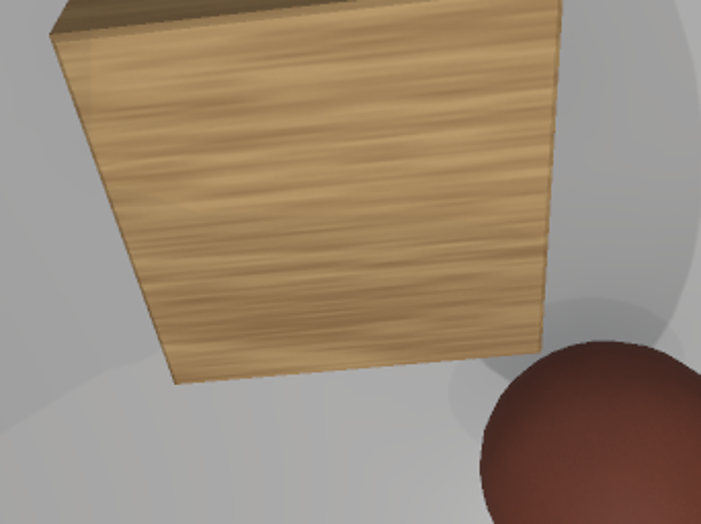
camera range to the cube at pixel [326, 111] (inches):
4
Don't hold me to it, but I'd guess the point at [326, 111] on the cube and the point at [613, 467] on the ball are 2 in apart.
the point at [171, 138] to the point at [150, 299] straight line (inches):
1
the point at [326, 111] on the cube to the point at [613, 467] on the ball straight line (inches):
4
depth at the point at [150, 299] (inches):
5
